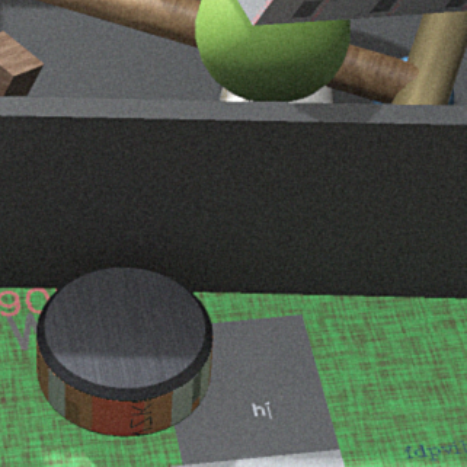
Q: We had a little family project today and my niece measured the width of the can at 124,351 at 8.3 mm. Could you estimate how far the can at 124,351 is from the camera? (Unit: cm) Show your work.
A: 8.3 mm can't be right, so I'll go by the picture.
True size ~ 8.3 cm
Edges: (37, 352), (211, 352)
Apparent size = 211 - 37 = 174 px
Focal length ~ 2340 px
Distance = focal length * true size / apparent size = 2340 * 8.3 / 174 = 111.6 cm
